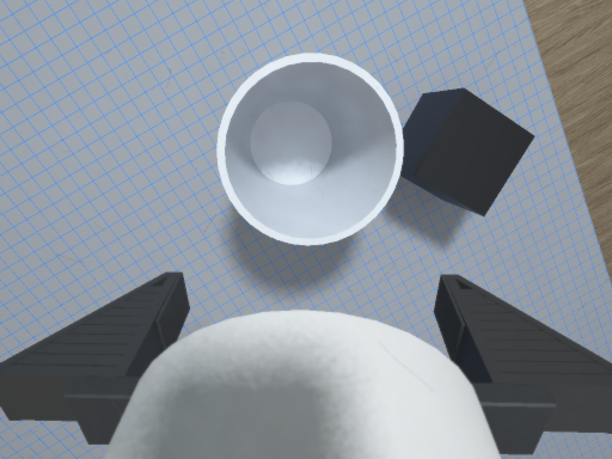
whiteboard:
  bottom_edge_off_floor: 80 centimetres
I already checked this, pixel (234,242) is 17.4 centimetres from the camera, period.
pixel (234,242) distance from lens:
17.4 centimetres.
